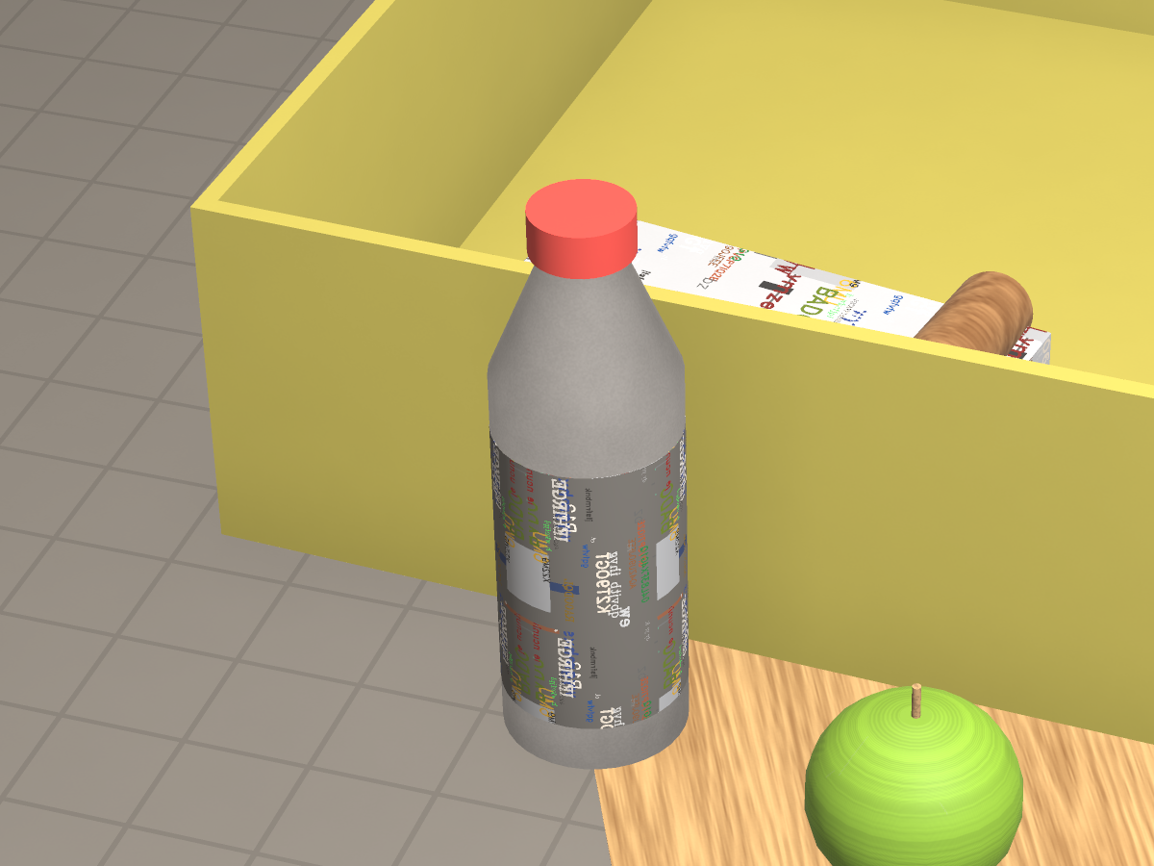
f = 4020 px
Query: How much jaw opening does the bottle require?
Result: 5.4 centimeters
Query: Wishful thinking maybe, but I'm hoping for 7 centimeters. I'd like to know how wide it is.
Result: That'd be about 5.4 centimeters.
